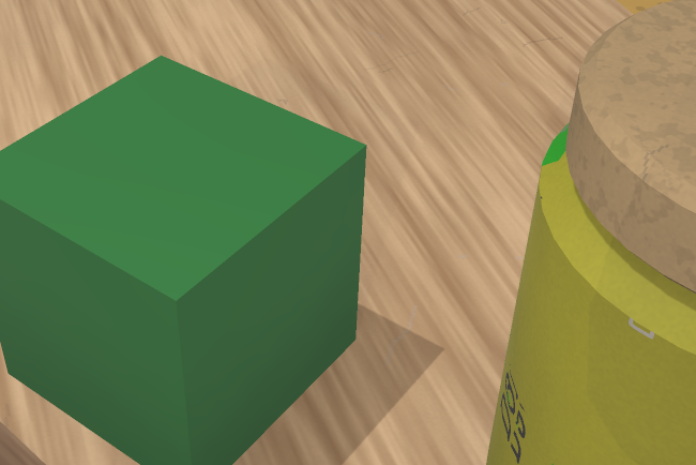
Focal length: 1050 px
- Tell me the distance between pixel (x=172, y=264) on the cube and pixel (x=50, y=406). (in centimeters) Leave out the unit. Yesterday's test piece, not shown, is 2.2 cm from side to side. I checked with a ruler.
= 6.4
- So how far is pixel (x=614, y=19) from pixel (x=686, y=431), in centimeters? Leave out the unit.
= 23.9
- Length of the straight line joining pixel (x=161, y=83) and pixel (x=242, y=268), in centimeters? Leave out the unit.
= 5.5
